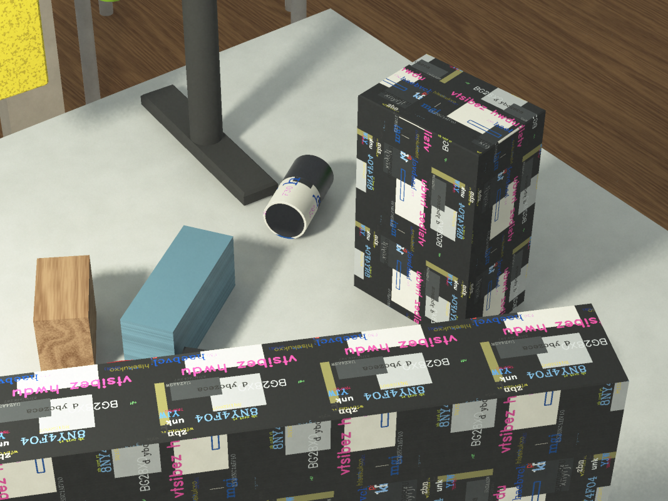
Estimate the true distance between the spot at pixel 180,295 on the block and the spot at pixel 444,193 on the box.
Roughly 18.4 cm in a straight line.
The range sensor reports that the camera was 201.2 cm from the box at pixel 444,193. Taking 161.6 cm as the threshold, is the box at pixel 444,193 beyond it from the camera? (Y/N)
Y
